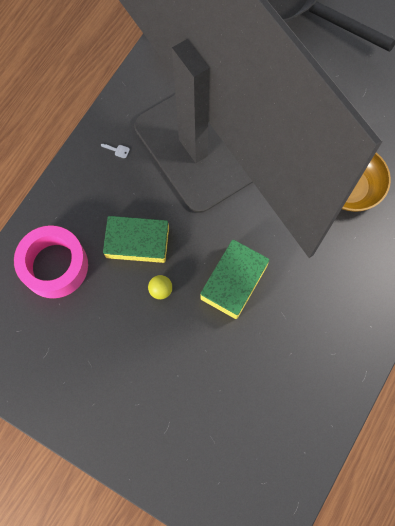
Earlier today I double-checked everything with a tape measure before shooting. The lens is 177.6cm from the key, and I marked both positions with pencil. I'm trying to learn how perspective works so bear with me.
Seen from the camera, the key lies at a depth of 177.6cm.
